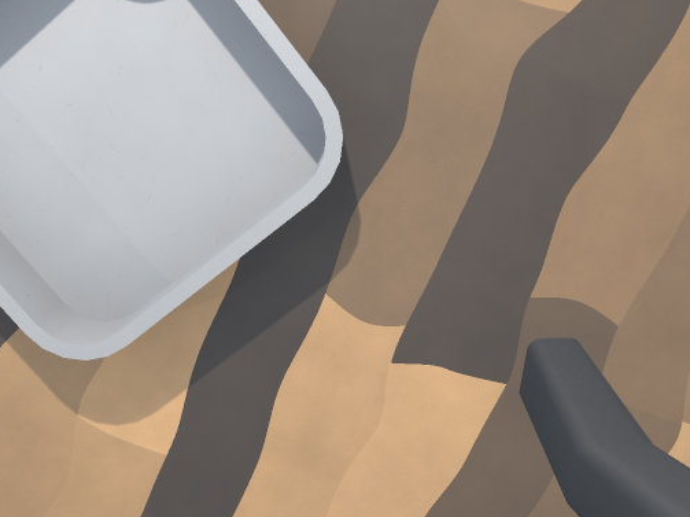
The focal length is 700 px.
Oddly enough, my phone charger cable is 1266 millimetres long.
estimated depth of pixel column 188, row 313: 358 millimetres
